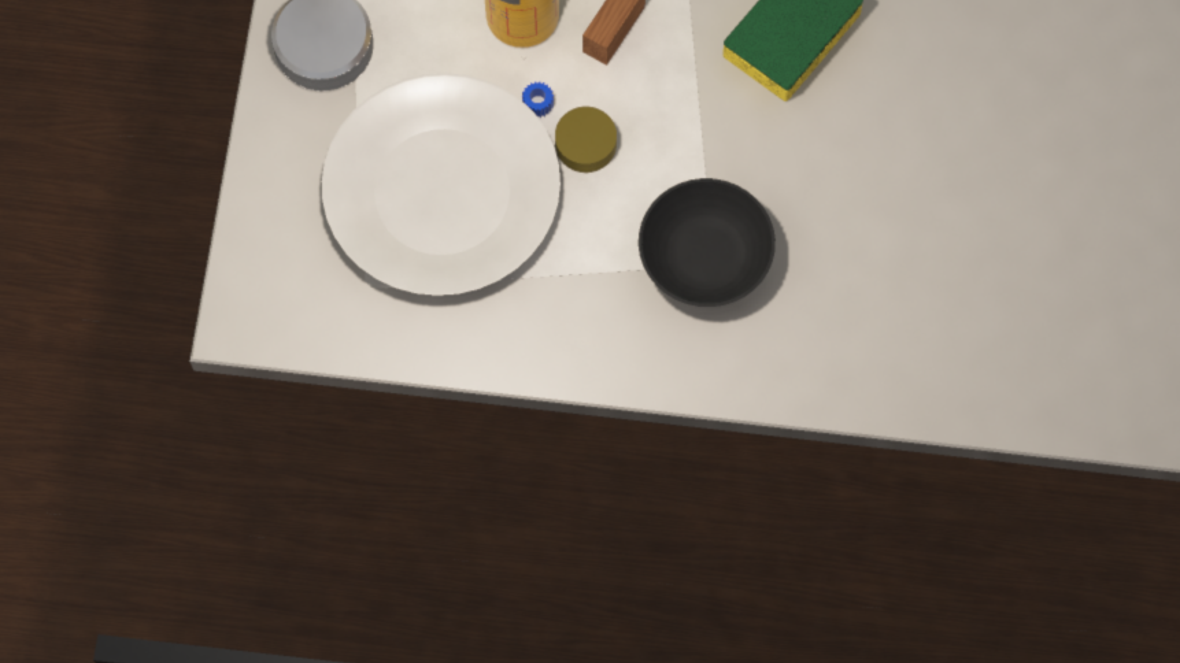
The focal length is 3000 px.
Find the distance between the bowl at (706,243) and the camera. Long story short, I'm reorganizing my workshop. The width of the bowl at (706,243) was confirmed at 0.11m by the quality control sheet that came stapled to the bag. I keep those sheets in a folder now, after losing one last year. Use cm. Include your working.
Physical size = 11.0 cm (from the question)
Edges: (639, 242), (775, 242)
Size in pixels = 775 - 639 = 136 px
Depth = focal length * physical size / size in pixels = 3000 * 11.0 / 136 = 242.6 cm
